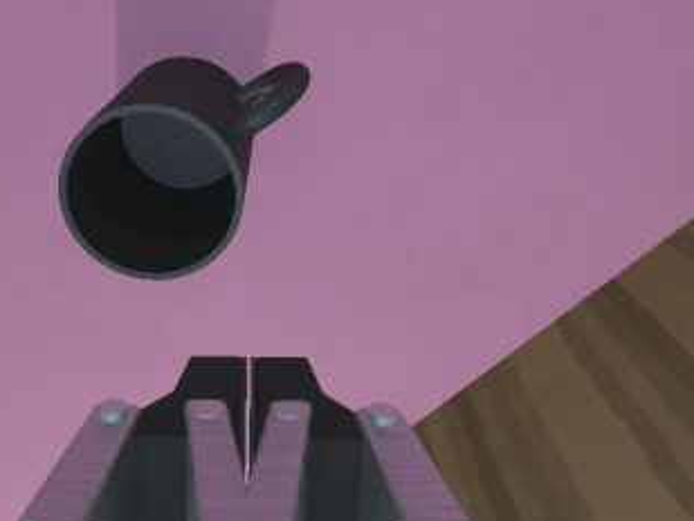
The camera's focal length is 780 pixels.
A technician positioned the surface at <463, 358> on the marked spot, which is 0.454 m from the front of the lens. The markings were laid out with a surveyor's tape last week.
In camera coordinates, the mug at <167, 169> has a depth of 0.392 m.
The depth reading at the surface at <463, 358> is 0.454 m.
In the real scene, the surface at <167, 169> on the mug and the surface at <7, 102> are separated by 0.088 m, point to point.
